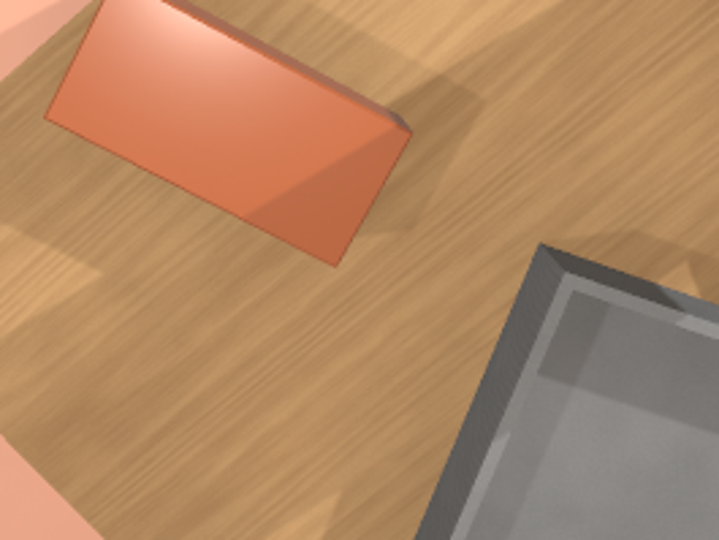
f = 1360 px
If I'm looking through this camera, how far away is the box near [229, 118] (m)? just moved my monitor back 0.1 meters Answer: Roughly 0.34 meters
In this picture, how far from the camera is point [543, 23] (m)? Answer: Roughly 0.37 meters
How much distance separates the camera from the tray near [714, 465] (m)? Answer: Roughly 0.41 meters
